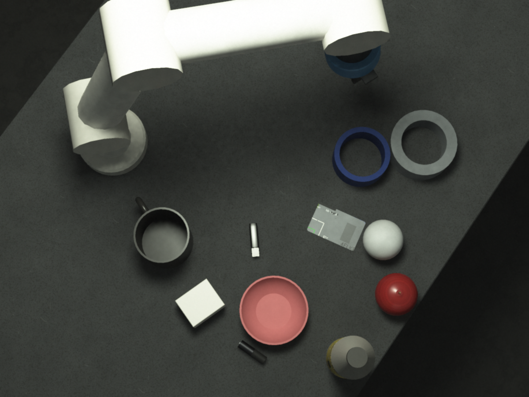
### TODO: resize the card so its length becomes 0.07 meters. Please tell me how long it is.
0.09 meters

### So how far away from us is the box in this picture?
1.59 meters

